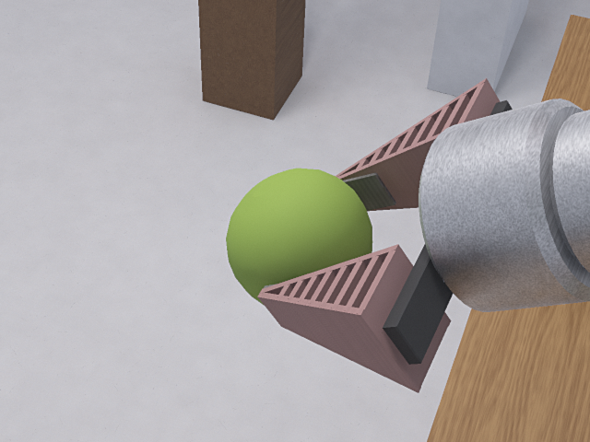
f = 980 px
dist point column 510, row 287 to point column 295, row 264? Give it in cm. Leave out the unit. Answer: 9.4
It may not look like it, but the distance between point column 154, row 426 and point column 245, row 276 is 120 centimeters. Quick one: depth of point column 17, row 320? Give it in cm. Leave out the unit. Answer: 168
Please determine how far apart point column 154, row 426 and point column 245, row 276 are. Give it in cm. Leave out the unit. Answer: 120
